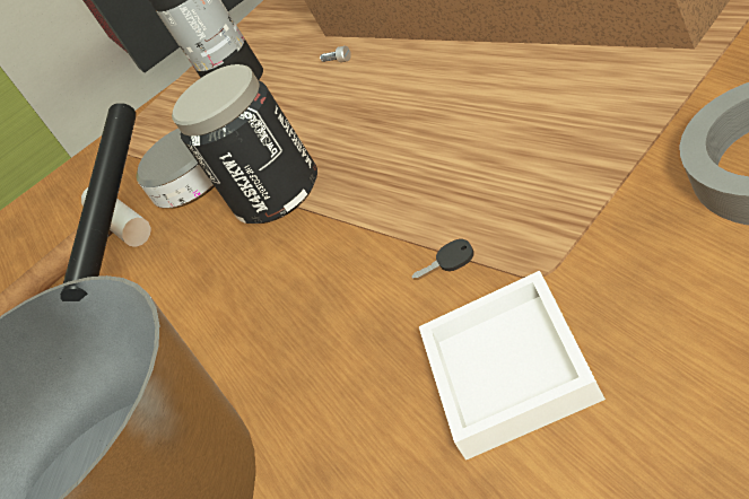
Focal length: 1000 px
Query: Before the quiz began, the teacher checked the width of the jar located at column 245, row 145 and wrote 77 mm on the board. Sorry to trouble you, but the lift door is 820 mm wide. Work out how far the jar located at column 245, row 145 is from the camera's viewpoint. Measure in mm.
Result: 766
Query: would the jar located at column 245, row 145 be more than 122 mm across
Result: No.
